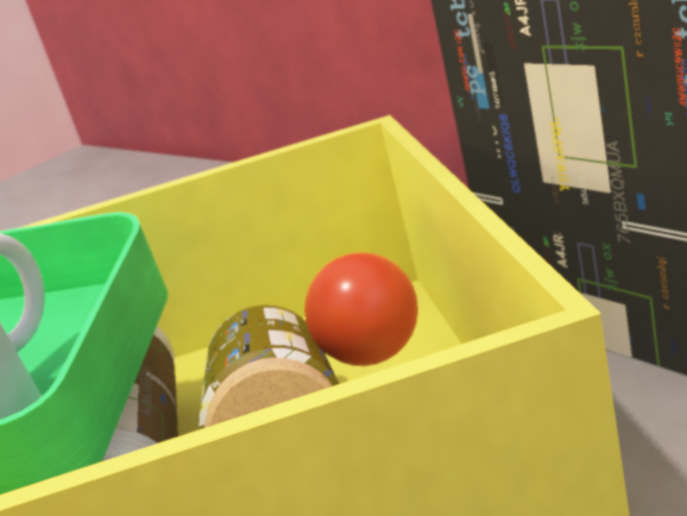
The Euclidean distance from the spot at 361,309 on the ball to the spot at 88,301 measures 174 mm.
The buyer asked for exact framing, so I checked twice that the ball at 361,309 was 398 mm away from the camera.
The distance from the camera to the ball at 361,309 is 398 mm.
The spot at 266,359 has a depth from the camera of 367 mm.
